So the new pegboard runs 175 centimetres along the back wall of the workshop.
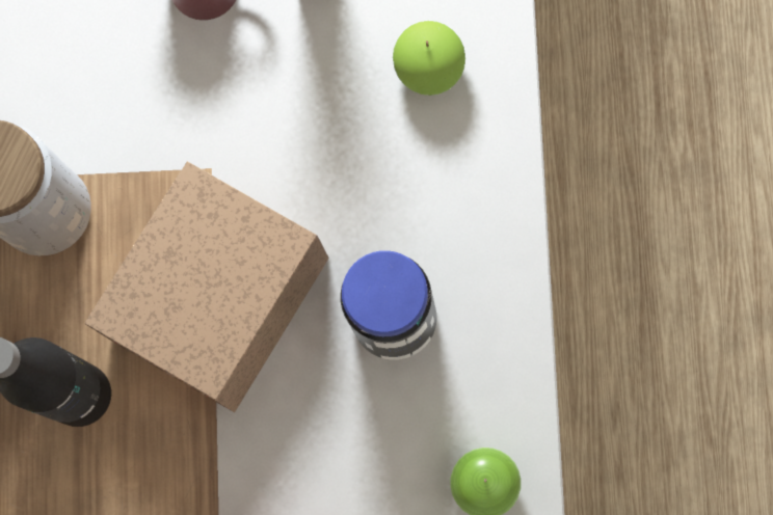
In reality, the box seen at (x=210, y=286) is 15.3 centimetres wide.
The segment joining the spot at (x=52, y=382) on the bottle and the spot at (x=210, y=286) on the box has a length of 16 centimetres.
